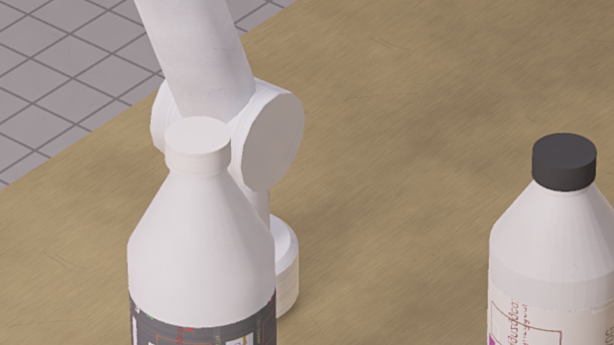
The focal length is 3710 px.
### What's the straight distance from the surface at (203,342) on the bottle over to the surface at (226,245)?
0.05 metres

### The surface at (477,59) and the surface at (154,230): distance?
0.45 metres

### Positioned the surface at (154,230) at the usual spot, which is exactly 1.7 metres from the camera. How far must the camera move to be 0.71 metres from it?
0.99 metres

